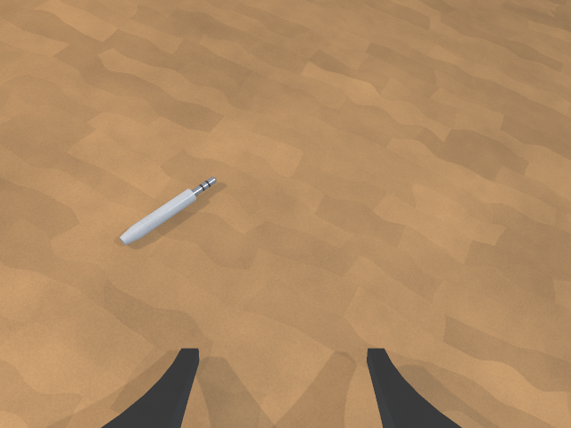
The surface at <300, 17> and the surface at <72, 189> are 19 cm apart.
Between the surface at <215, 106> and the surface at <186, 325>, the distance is 12 cm.
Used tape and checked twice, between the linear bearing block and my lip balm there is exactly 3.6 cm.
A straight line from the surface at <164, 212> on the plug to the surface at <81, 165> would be 5 cm long.
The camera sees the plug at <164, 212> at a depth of 19 cm.
